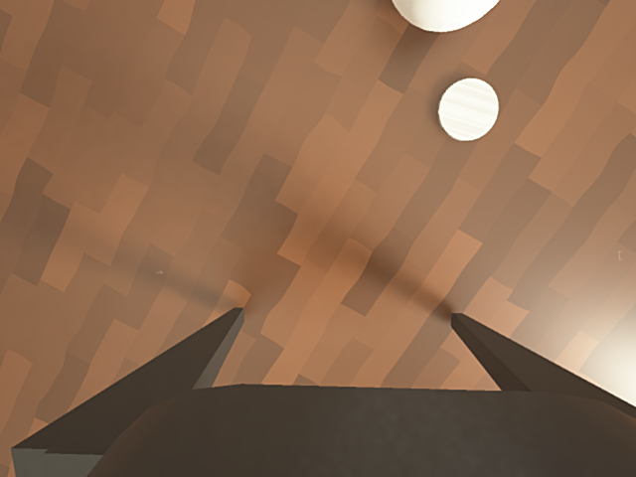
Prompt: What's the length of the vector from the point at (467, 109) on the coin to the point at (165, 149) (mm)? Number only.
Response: 98

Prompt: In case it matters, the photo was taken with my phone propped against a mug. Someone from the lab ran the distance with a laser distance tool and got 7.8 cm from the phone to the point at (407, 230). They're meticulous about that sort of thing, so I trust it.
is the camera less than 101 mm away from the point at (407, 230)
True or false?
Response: True

